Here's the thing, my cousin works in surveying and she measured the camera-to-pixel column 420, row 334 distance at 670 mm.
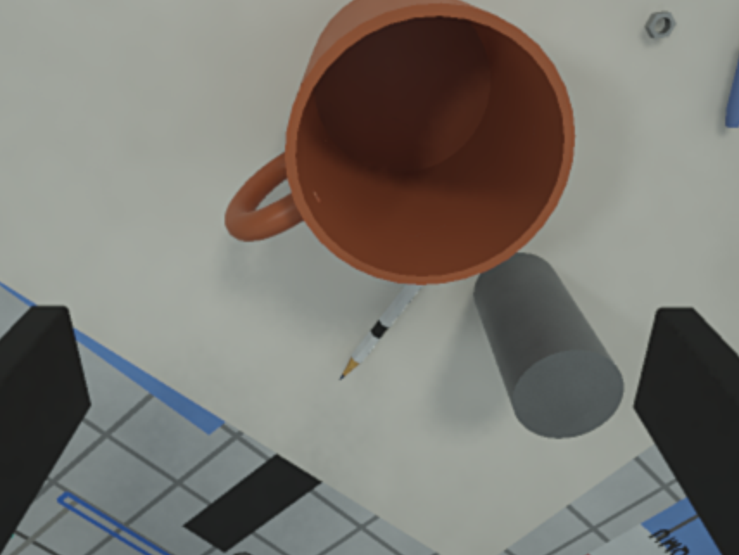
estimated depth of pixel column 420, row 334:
670 mm.
